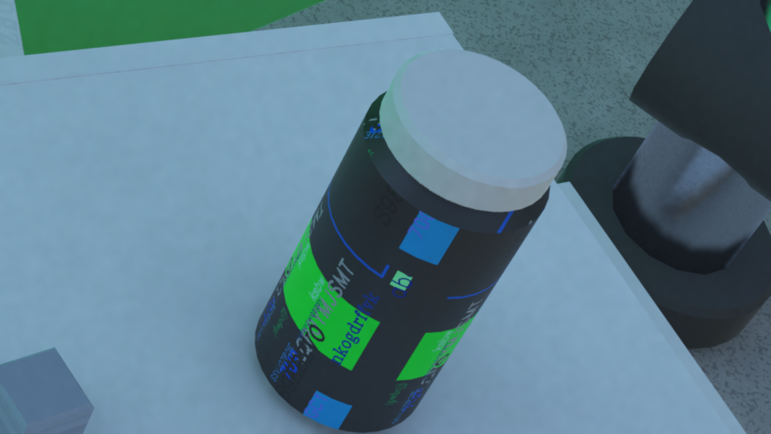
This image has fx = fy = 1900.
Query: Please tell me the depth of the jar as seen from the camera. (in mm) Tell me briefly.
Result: Somewhere near 584 mm.
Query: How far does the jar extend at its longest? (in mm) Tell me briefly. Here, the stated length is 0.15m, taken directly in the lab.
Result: It's 150 mm long.
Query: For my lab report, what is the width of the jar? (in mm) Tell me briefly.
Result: 67 mm
